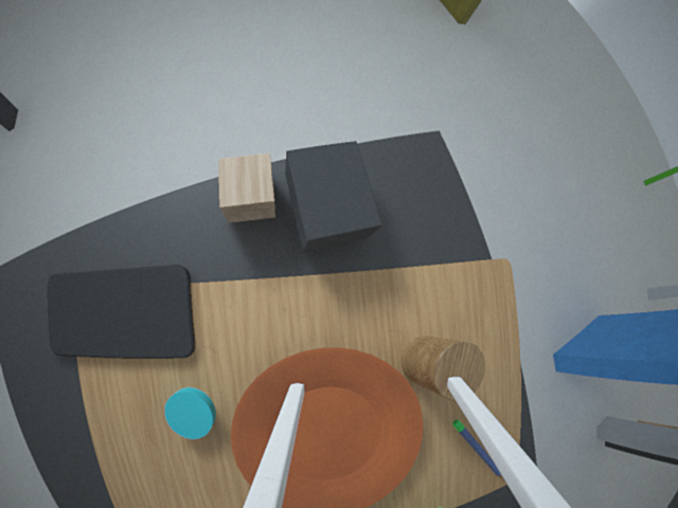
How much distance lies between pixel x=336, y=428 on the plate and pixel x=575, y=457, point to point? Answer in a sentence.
Measured point to point, pixel x=336, y=428 on the plate and pixel x=575, y=457 are 1999mm apart.

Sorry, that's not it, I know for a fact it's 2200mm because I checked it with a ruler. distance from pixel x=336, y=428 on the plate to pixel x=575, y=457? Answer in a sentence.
In the real scene, pixel x=336, y=428 on the plate and pixel x=575, y=457 are separated by 2200mm, point to point.

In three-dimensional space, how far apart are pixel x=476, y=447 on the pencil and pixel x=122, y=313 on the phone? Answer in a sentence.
In the real scene, pixel x=476, y=447 on the pencil and pixel x=122, y=313 on the phone are separated by 380mm, point to point.

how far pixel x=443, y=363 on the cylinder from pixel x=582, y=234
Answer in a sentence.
The direct distance between pixel x=443, y=363 on the cylinder and pixel x=582, y=234 works out to 1999mm.

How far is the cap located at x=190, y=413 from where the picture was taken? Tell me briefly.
The cap located at x=190, y=413 is at a depth of 218mm.

